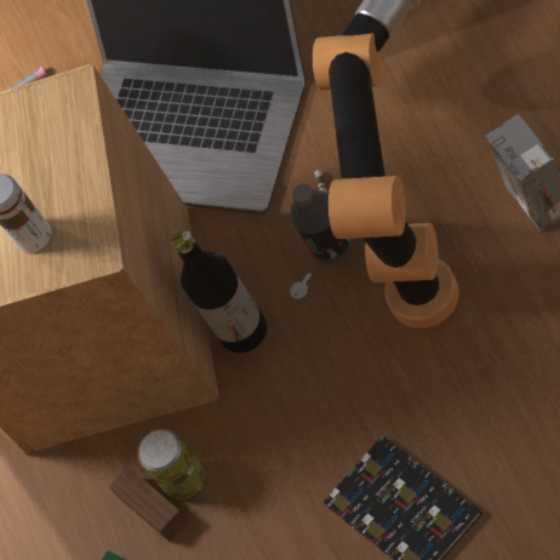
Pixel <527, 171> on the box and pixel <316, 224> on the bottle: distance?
32 cm
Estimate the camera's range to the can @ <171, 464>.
328 cm
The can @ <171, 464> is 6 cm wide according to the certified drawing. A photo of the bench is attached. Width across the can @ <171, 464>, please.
6 cm
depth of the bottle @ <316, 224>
314 cm
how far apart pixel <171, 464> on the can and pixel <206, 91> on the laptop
65 cm
